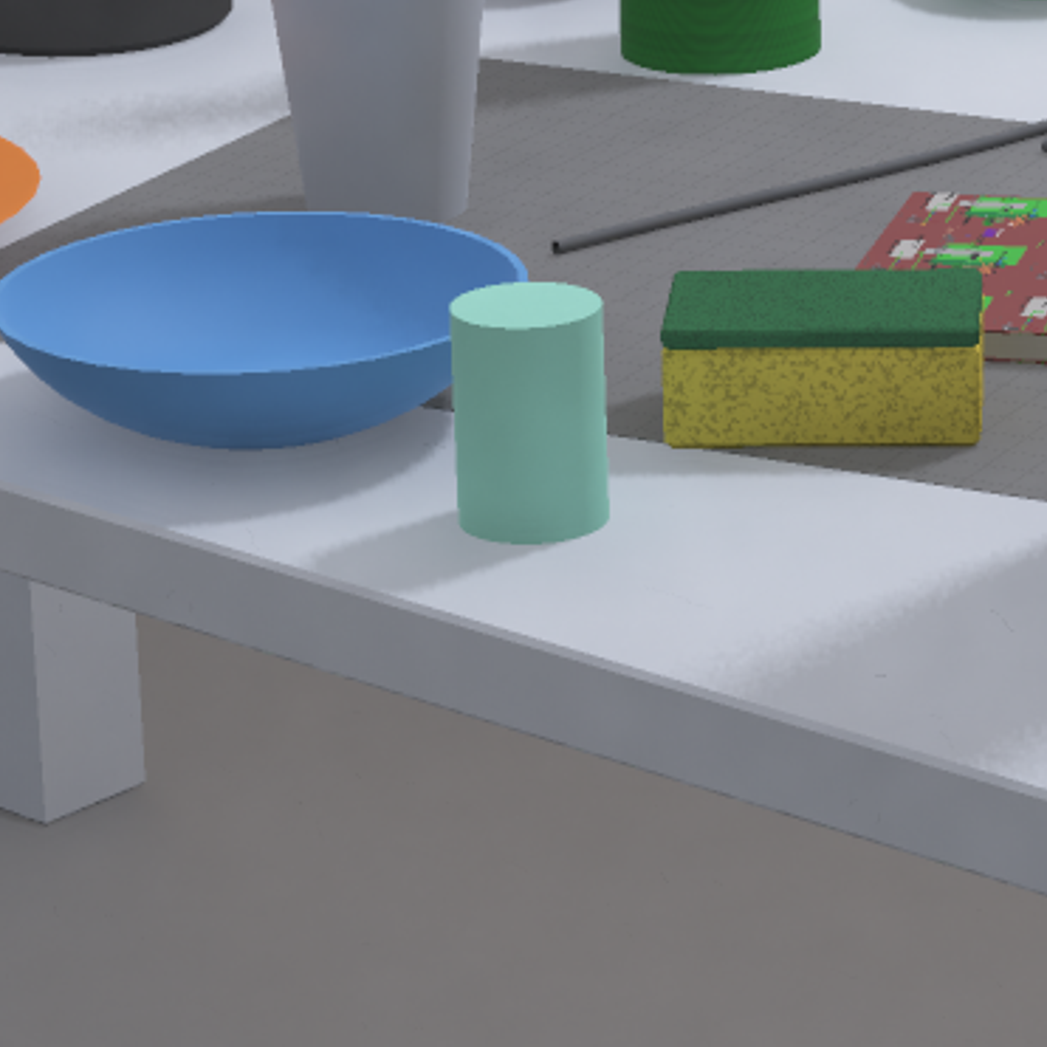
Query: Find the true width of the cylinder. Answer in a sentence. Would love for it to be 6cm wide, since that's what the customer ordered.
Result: Measured across, the cylinder comes to 4cm.
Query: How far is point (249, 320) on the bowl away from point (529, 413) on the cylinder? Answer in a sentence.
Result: A straight line from point (249, 320) on the bowl to point (529, 413) on the cylinder would be 21cm long.
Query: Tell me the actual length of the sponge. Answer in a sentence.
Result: The longest visible dimension of the sponge is 10cm.
